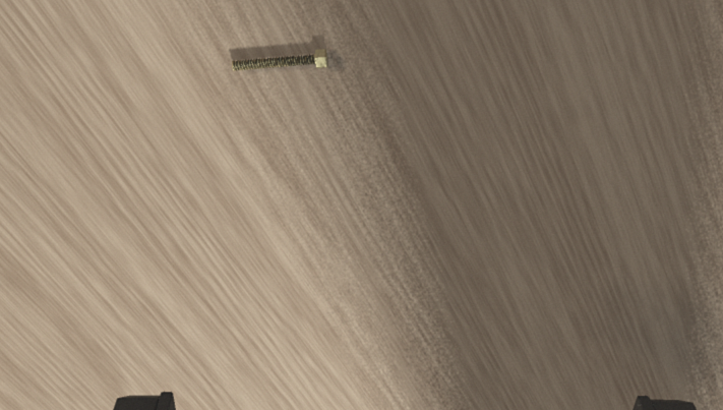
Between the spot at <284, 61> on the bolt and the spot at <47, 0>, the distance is 6 centimetres.
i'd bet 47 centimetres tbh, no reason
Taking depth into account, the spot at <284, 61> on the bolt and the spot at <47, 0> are 6 centimetres apart.
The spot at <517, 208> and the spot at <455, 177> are 2 centimetres apart.
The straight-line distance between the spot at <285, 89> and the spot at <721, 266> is 15 centimetres.
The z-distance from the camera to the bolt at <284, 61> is 20 centimetres.
